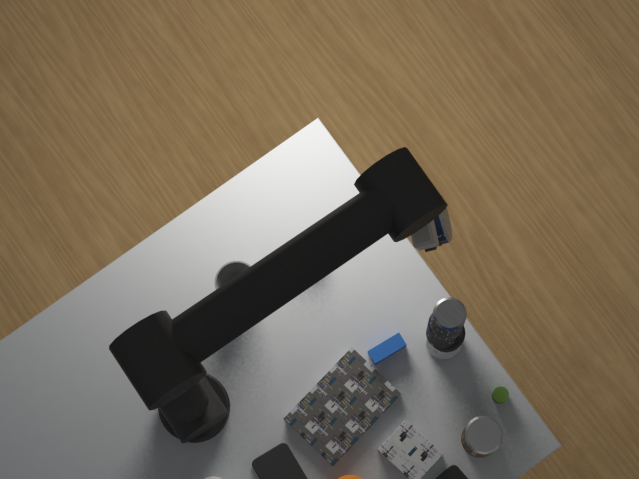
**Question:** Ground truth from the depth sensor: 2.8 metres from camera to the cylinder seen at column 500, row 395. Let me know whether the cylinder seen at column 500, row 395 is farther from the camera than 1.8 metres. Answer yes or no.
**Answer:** yes

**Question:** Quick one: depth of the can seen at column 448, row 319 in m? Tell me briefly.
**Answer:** 2.5 metres.

